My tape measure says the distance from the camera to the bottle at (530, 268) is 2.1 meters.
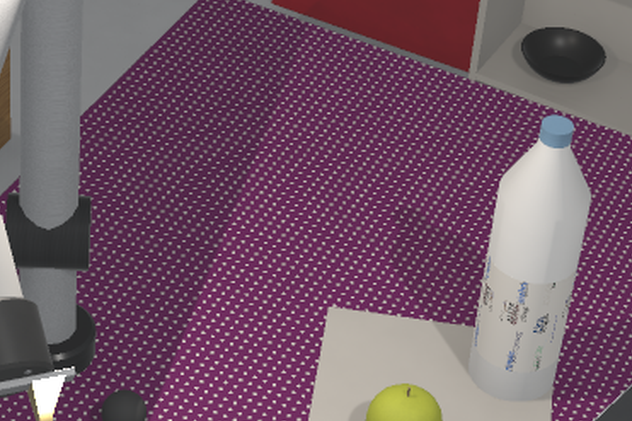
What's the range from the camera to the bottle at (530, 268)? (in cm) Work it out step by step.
Depth ~ 210.0 cm, as given
Answer: 210.0 cm
